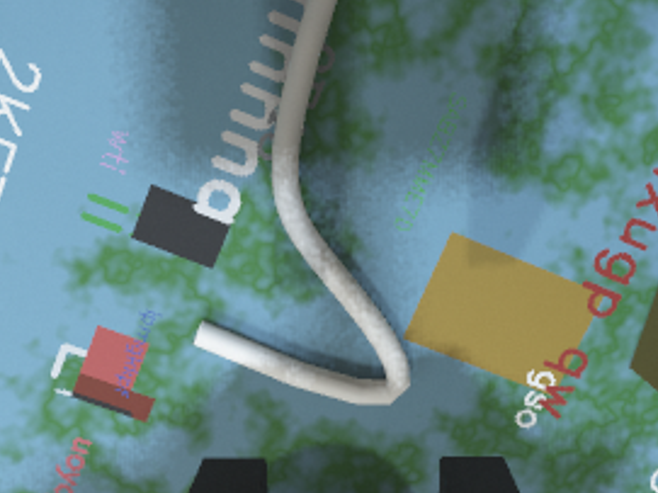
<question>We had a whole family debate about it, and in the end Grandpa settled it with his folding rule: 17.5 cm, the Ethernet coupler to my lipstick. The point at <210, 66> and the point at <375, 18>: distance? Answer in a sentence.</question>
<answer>The vector from the point at <210, 66> to the point at <375, 18> has a length of 3.2 cm.</answer>
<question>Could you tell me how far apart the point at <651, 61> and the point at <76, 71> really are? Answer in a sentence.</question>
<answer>In the real scene, the point at <651, 61> and the point at <76, 71> are separated by 10.8 cm, point to point.</answer>
